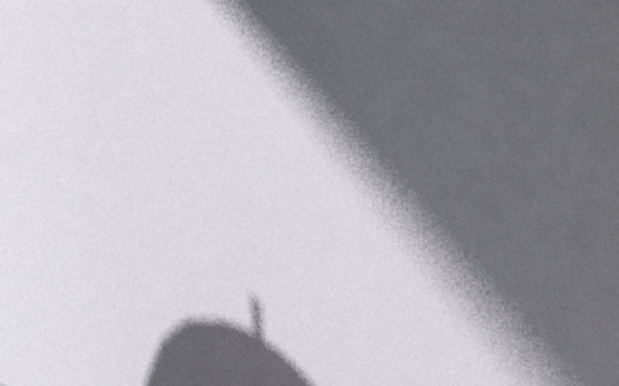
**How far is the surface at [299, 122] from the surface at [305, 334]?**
4.2 cm

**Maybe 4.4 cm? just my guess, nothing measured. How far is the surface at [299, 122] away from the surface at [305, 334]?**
4.2 cm

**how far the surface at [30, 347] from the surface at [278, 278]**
11.1 cm

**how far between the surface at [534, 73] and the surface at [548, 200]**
2.1 cm

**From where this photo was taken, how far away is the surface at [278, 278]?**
48.2 cm

